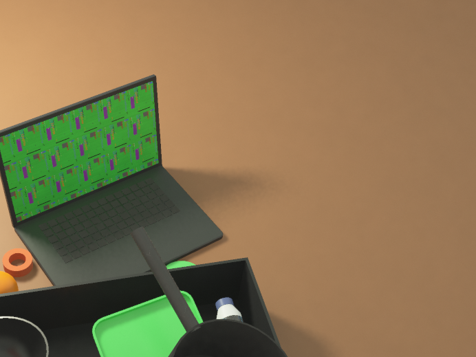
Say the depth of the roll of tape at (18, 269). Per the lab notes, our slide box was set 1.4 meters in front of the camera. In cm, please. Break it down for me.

Actual span ≈ 5.5 cm
Edge pixels: (3, 262), (32, 262)
Span in the image = 32 - 3 = 29 px
Focal length ≈ 770 px
Distance = focal length * actual span / span in the image = 770 * 5.5 / 29 = 146.0 cm
